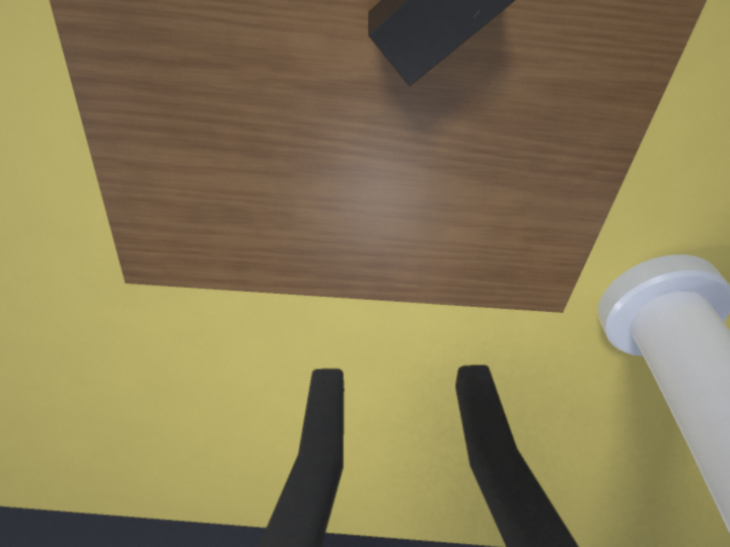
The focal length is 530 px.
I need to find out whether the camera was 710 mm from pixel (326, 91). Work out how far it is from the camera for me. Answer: approximately 303 mm
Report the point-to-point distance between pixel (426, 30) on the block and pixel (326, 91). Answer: approximately 80 mm
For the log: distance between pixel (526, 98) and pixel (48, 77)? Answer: approximately 274 mm
